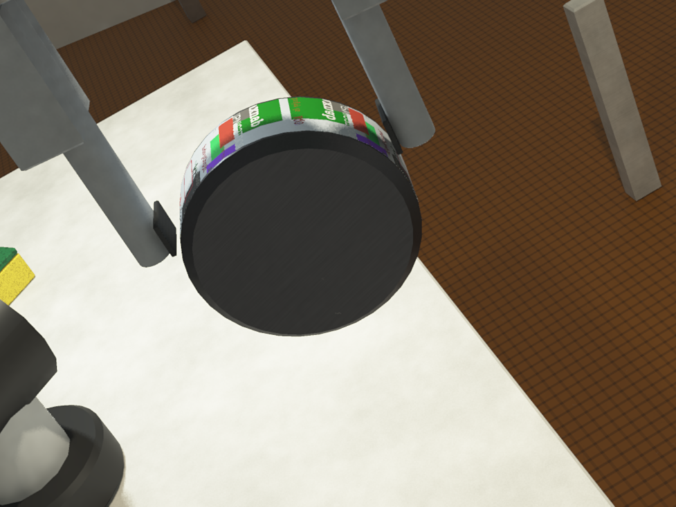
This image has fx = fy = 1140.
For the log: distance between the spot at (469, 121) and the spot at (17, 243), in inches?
71.7 in.

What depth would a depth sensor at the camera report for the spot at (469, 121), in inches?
110.7 in.

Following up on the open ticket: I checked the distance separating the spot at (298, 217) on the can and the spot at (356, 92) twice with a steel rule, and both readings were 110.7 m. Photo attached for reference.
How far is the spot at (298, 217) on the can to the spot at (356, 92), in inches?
Roughly 110.7 in. The 110.7 m figure must have the wrong number or unit.

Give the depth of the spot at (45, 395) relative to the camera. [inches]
35.9 in.

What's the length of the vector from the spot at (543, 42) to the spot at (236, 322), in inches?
104.9 in.

